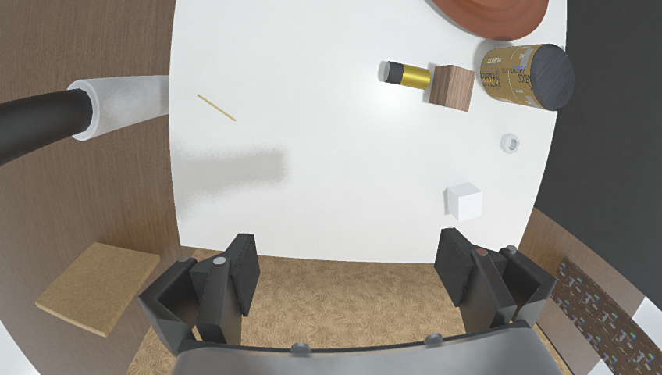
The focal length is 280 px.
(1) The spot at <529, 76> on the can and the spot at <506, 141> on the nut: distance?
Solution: around 13.5 centimeters
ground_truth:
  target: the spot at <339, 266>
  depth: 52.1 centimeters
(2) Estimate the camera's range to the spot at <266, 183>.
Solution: around 38.4 centimeters
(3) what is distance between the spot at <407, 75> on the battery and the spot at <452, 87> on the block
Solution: around 5.6 centimeters
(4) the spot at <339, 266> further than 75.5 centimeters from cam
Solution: no
